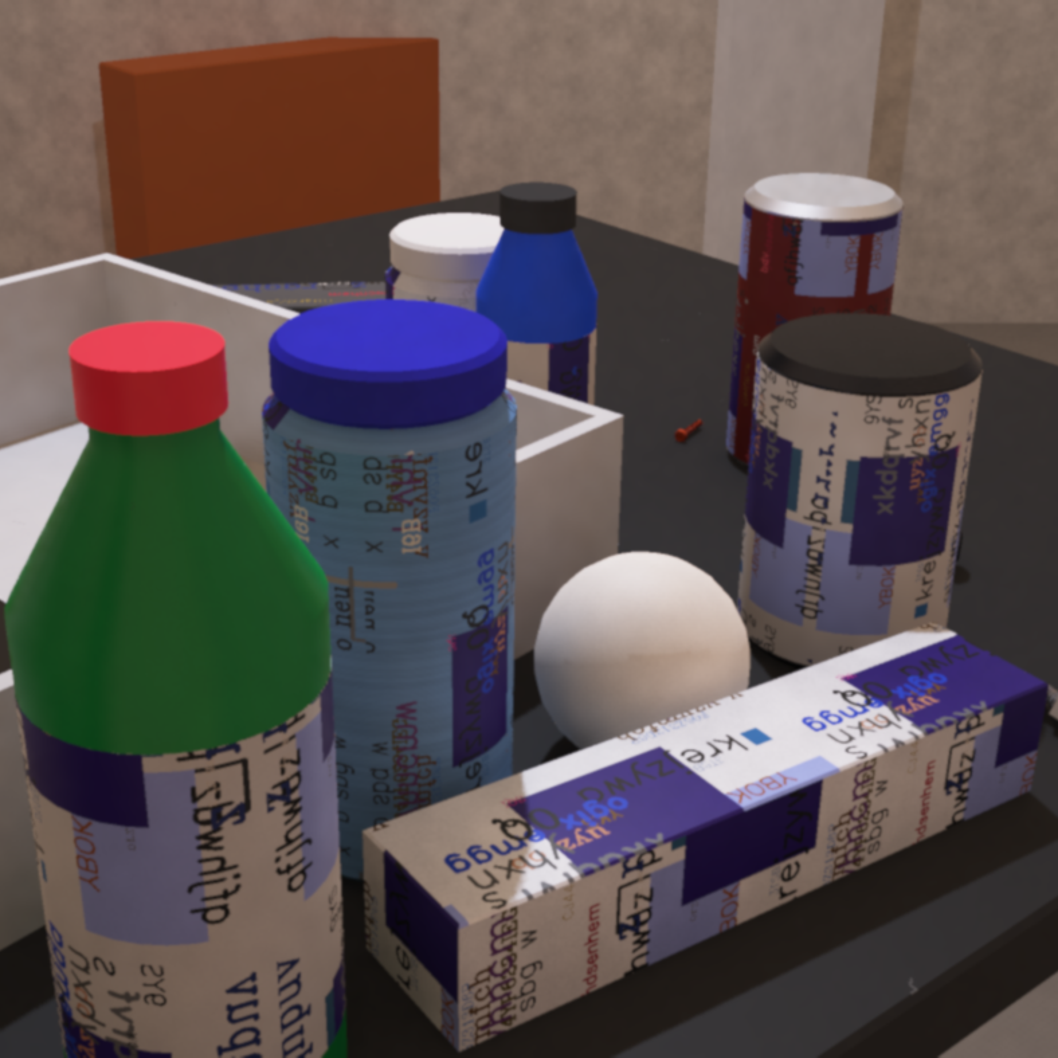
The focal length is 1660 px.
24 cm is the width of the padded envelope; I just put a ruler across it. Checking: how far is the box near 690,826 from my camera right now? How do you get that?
Actual span ≈ 5.9 cm
Opposite edges: (671, 718), (745, 919)
Apparent span = sqrt((745 - 671)^2 + (919 - 718)^2) = 214 px
Distance = focal length * actual span / apparent span = 1660 * 5.9 / 214 = 45.8 cm
